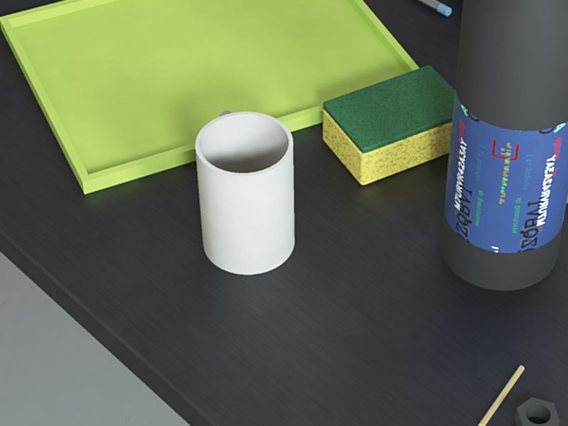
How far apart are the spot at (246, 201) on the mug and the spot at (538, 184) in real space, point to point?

Around 205 millimetres.

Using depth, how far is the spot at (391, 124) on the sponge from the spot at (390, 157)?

Around 26 millimetres.

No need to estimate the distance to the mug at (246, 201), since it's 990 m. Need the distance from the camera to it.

990 m can't be right. It looks like about 989 millimetres.

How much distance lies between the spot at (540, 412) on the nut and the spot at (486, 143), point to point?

Around 185 millimetres.

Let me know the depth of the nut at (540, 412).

Around 936 millimetres.

